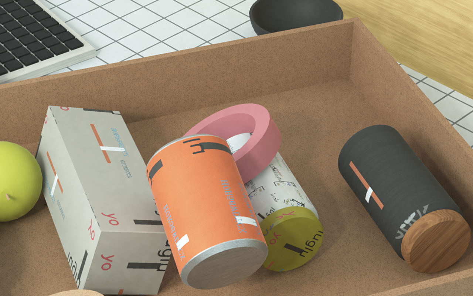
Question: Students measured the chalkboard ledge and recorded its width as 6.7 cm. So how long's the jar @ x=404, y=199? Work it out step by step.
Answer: Depth ≈ 107.4 cm
Edge pixels: (355, 133), (452, 263)
Span in pixels = √((452 − 355)² + (263 − 133)²) = 162 px
Focal length ≈ 1180 px
Actual span = depth × span in pixels ÷ focal length = 107.4 × 162 ÷ 1180 = 14.7 cm
